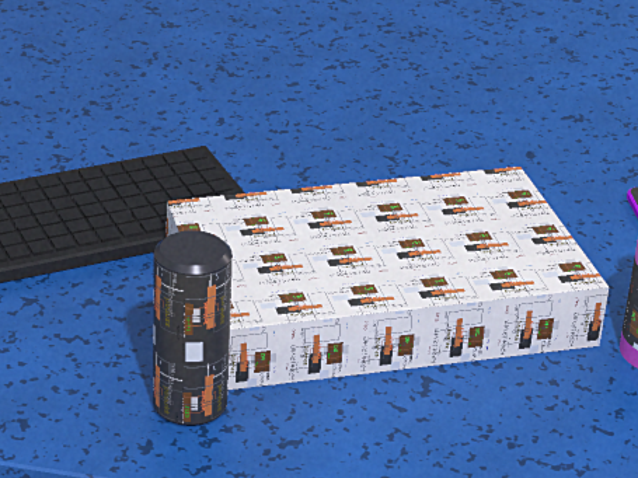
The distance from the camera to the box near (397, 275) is 1.4 meters.
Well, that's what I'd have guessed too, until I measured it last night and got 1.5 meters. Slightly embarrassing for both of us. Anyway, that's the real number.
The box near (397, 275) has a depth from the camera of 1.5 meters.
